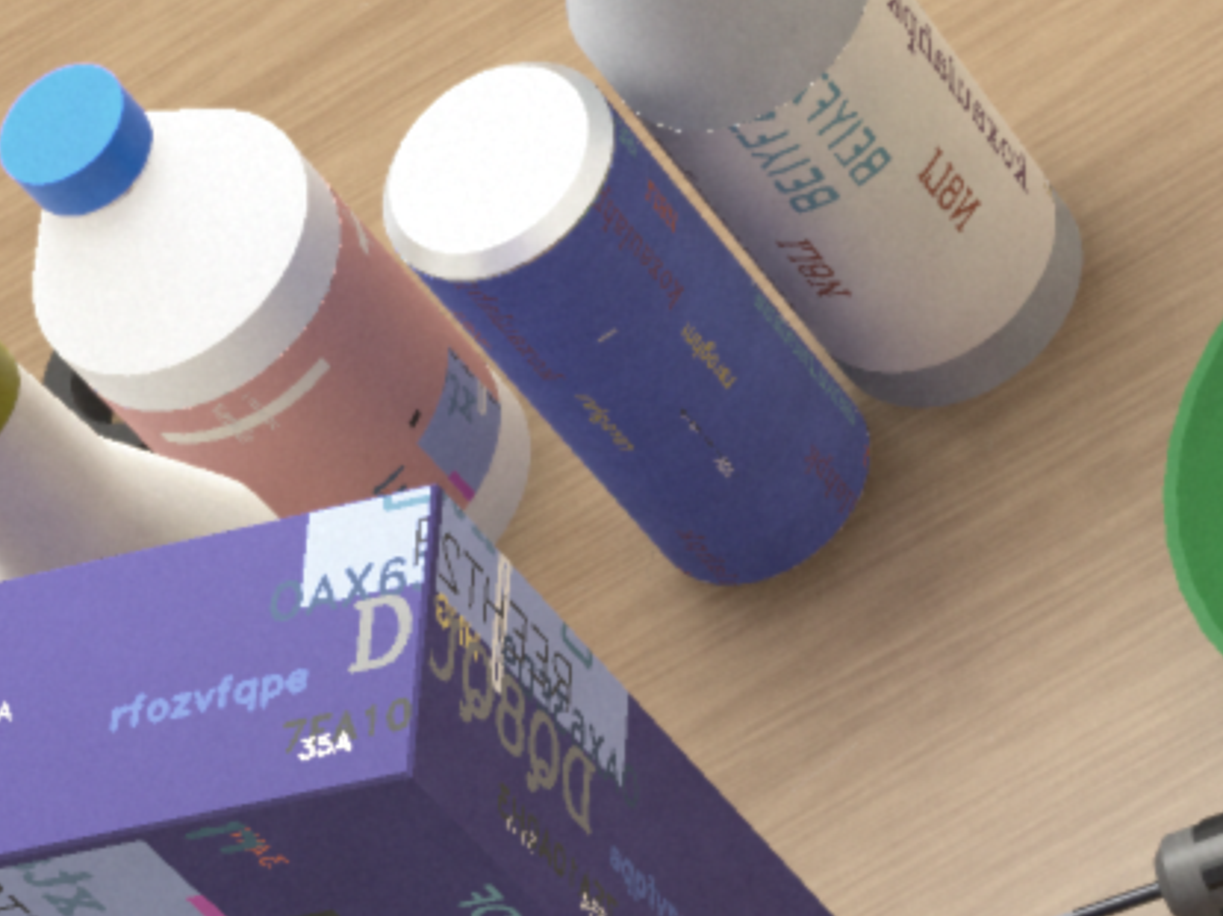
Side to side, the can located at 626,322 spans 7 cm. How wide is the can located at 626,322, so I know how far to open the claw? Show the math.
Physical size ≈ 7.0 cm, as given
No estimate is needed, so the answer is 7.0 cm.
